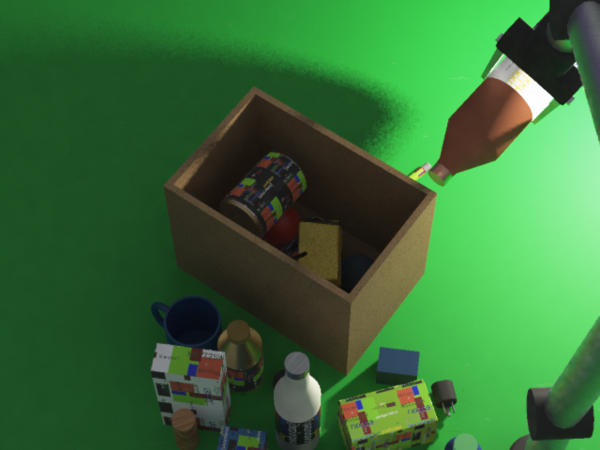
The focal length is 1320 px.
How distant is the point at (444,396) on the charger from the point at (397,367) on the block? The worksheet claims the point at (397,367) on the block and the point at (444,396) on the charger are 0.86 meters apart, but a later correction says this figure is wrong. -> Roughly 0.08 meters
